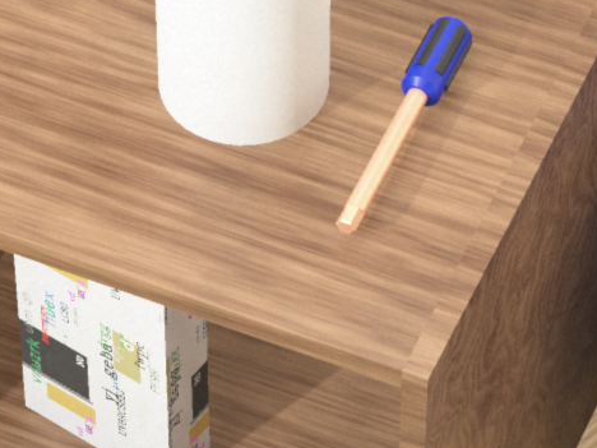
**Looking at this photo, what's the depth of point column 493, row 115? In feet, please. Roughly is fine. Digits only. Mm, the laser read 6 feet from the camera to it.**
6

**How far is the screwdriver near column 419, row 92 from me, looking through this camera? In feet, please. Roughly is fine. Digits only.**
6

